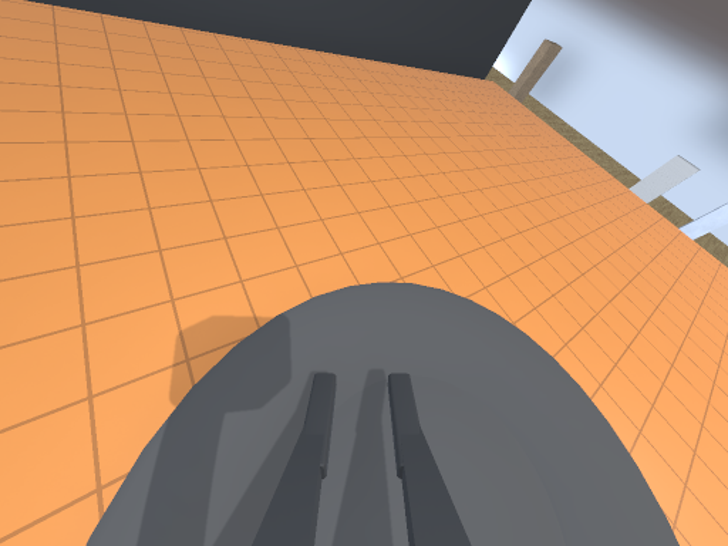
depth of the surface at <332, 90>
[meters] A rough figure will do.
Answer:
0.3 metres
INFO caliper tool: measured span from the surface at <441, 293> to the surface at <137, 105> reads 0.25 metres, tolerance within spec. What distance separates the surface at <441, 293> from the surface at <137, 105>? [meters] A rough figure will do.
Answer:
0.25 metres
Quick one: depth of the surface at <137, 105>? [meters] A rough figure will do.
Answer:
0.18 metres
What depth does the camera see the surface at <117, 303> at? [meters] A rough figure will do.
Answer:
0.11 metres
